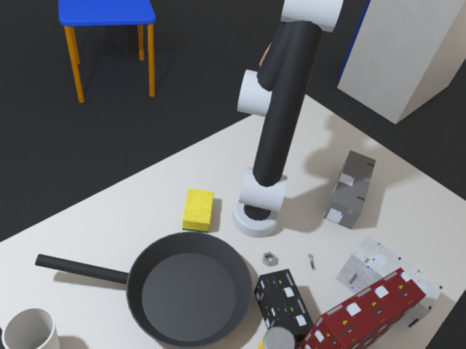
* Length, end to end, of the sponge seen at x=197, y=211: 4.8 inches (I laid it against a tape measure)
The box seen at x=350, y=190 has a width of 3.6 inches.
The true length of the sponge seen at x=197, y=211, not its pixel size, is 4.8 inches.
